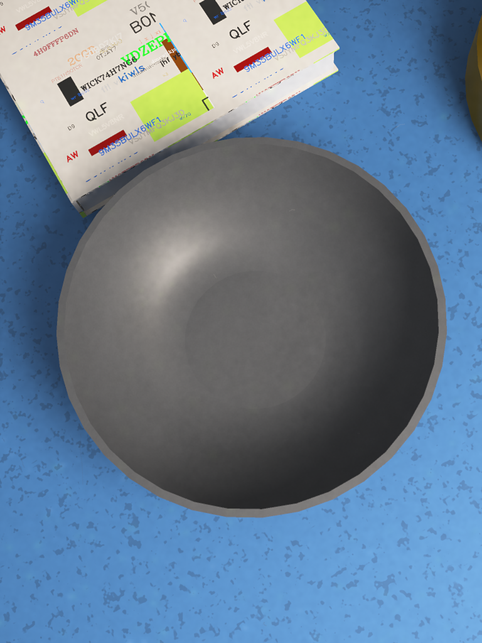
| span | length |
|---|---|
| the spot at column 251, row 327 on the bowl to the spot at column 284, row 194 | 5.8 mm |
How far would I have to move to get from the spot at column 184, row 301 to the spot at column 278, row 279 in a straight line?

It's about 4.2 centimeters.

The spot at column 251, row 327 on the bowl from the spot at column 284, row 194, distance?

5.8 mm can't be right. It looks like about 5.8 centimeters.

